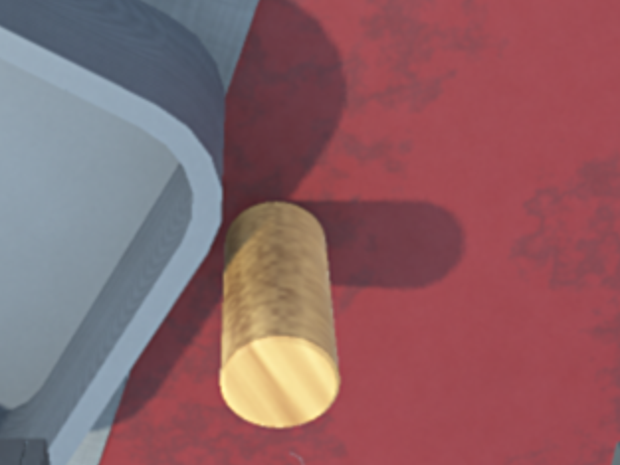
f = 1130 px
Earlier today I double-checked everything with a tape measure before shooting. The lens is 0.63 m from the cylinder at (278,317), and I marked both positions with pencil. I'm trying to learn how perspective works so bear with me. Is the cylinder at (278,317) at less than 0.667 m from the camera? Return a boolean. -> True
